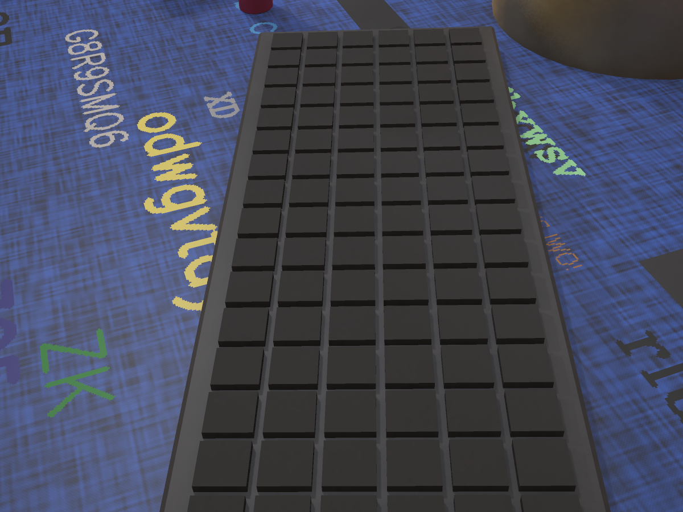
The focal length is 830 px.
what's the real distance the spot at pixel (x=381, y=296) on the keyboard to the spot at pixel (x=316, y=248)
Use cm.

3 cm

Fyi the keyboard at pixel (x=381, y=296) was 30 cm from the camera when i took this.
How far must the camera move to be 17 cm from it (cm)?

13 cm

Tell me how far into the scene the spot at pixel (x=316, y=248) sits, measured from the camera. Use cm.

32 cm

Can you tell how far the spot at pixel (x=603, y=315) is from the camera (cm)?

31 cm

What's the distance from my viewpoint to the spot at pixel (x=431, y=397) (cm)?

26 cm

